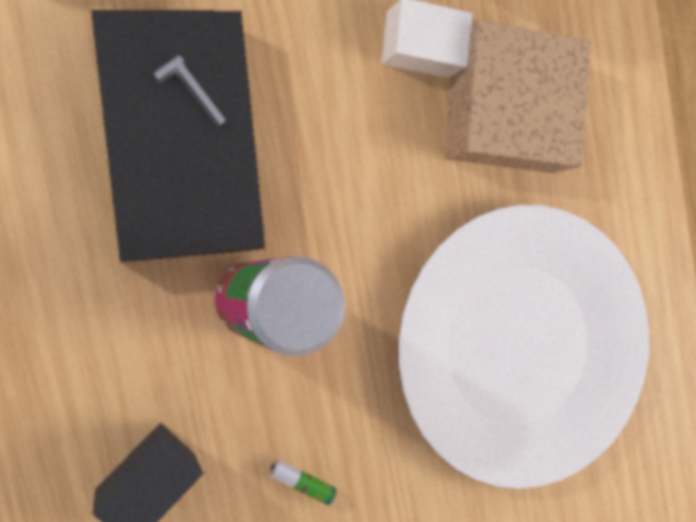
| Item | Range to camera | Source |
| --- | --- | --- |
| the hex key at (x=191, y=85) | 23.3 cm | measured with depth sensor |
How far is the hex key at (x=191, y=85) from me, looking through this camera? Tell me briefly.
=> 23.3 cm from the camera.
